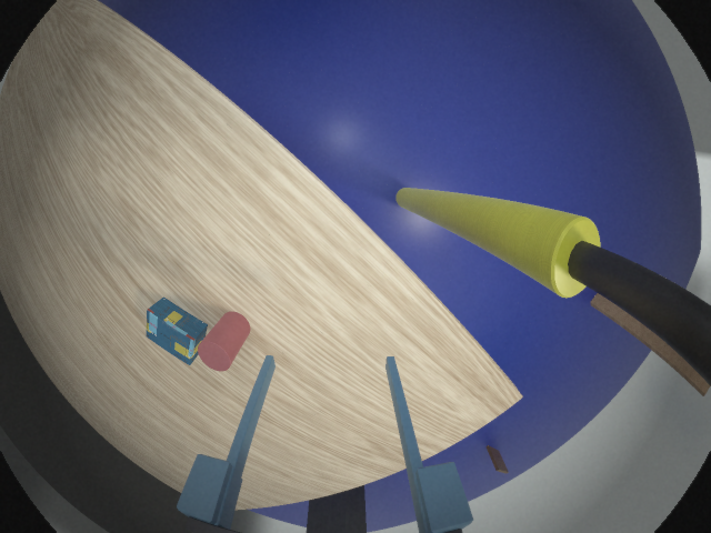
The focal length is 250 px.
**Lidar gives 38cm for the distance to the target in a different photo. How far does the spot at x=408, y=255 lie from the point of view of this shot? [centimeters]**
110.7cm

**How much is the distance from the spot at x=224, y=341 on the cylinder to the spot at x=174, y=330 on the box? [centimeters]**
6.6cm

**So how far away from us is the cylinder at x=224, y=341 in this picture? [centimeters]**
17.7cm

